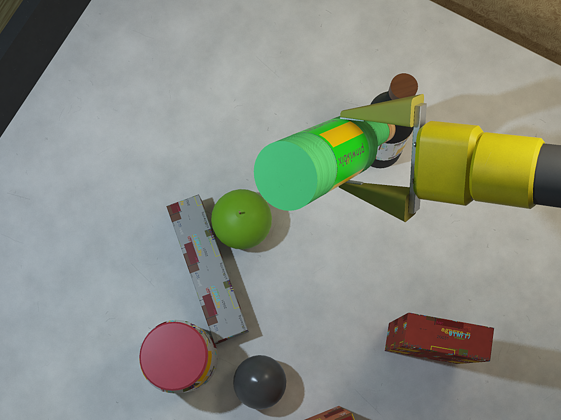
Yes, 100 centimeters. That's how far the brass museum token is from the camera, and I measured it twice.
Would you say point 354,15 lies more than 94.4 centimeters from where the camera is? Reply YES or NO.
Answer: YES
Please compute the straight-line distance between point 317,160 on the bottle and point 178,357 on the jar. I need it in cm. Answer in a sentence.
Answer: From point 317,160 on the bottle to point 178,357 on the jar it is 36.9 centimeters.
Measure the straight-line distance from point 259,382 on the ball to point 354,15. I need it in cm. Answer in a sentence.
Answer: Taking depth into account, point 259,382 on the ball and point 354,15 are 53.4 centimeters apart.
